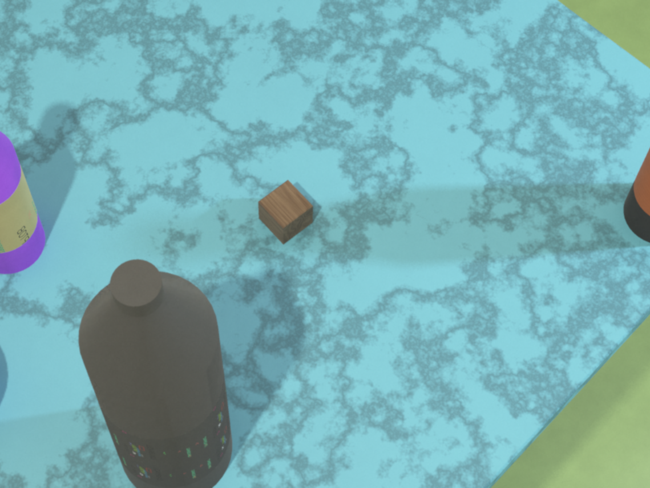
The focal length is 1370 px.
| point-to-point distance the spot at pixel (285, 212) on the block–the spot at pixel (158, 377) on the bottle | 32 cm |
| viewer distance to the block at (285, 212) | 112.7 cm |
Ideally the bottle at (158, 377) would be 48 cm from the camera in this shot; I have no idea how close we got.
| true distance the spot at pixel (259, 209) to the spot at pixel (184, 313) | 32.2 cm |
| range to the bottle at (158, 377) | 83.3 cm |
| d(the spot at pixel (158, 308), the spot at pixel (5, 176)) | 26.7 cm |
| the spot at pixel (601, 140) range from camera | 120.1 cm |
